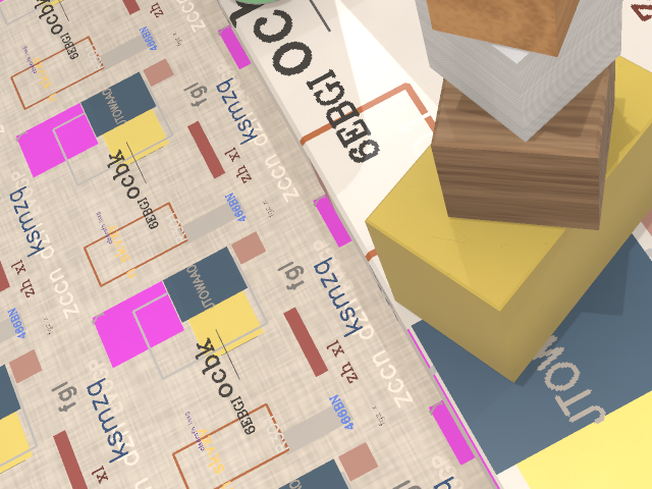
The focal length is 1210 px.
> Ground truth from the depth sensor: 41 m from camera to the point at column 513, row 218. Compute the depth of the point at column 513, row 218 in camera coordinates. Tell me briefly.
That 41 m doesn't fit this picture. I'd estimate 40.9 centimeters.
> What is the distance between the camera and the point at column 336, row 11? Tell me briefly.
Its depth is about 55.9 centimeters.
